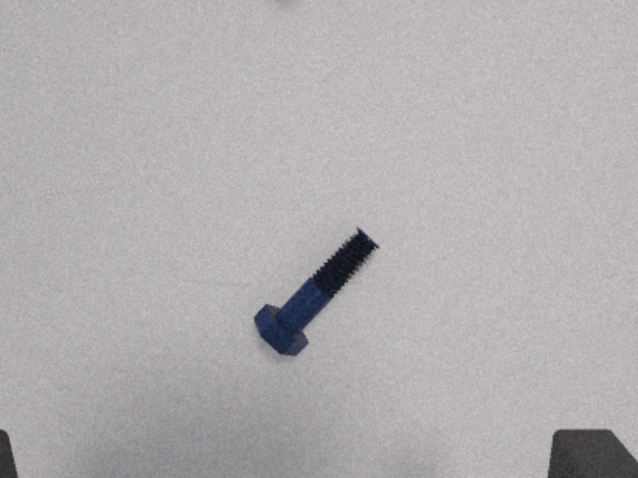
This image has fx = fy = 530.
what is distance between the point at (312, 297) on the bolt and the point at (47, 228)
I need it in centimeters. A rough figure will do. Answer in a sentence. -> I'd say 7 cm.
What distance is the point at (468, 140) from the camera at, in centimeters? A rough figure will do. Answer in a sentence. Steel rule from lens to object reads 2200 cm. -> About 13 cm, going by the photo. Is 2200 cm a typo?
